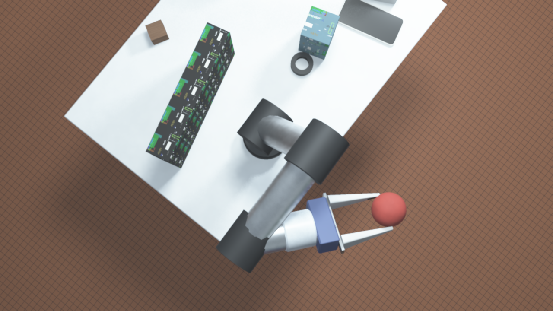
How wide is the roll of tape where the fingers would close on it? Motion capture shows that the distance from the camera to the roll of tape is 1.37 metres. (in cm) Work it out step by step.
Distance from the camera ~ 137.0 cm (from the question)
Edge pixels: (290, 62), (312, 65)
Apparent size = sqrt((312 - 290)**2 + (65 - 62)**2) = 22 px
Focal length ~ 650 px
Actual size = distance from the camera * apparent size / focal length = 137.0 * 22 / 650 = 4.6 cm
